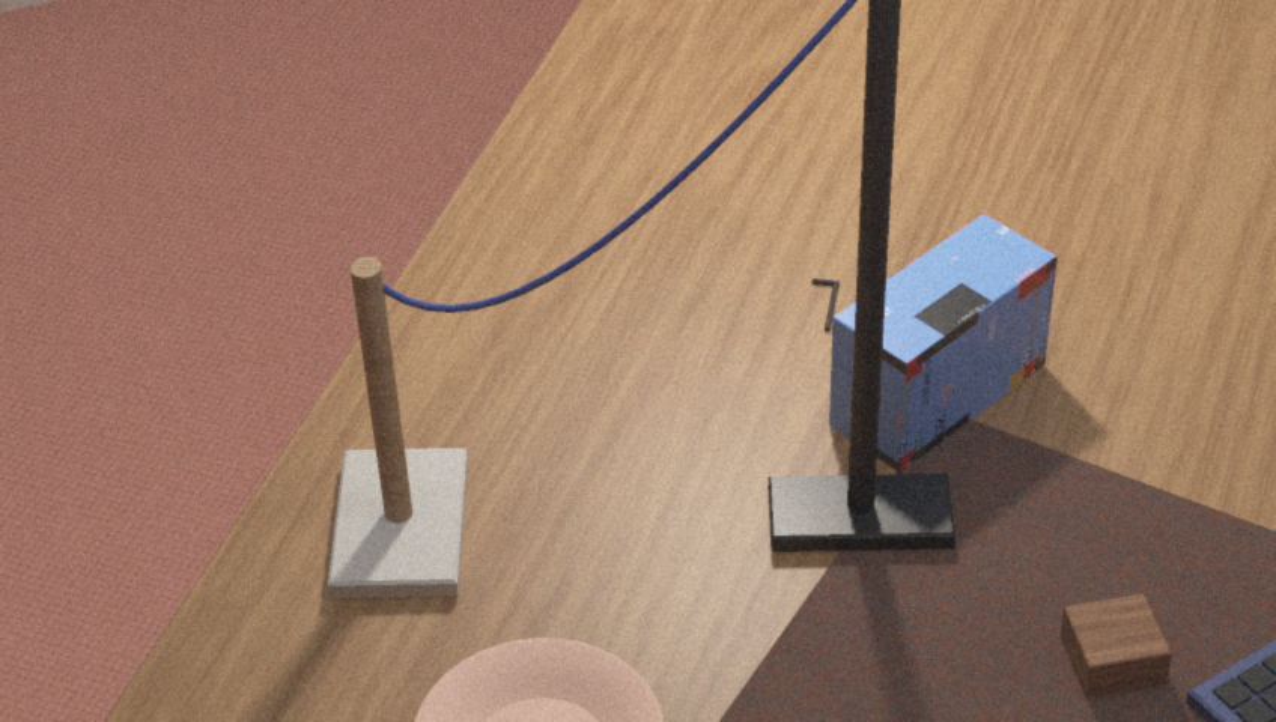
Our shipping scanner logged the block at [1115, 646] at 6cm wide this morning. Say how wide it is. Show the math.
True size ≈ 6.0 cm, as given
Answer: 6.0 cm
